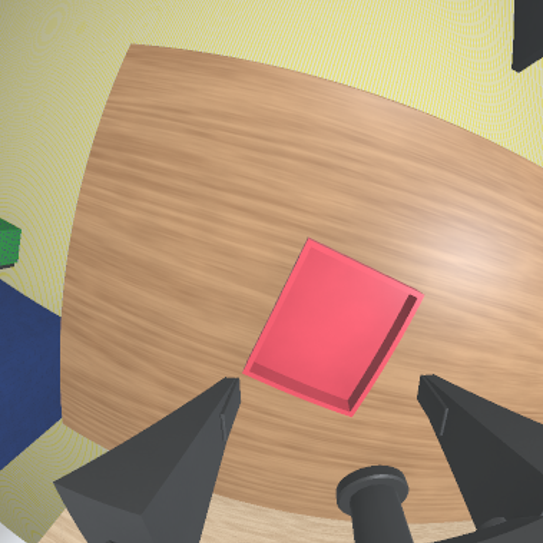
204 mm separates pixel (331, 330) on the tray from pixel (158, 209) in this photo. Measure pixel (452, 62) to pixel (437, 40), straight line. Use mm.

119

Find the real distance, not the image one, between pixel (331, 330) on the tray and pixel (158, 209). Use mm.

204

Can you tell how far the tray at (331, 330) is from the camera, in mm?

300

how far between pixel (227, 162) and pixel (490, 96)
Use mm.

1391

